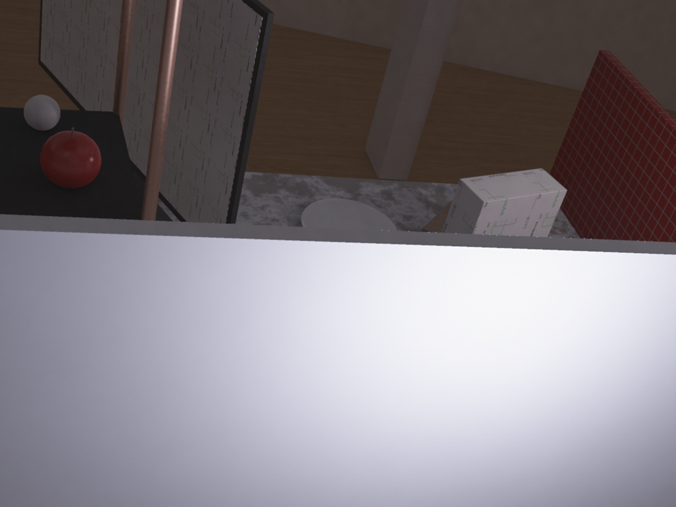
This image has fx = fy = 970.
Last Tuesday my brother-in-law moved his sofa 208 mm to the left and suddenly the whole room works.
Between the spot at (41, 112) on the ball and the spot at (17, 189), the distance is 116 mm.
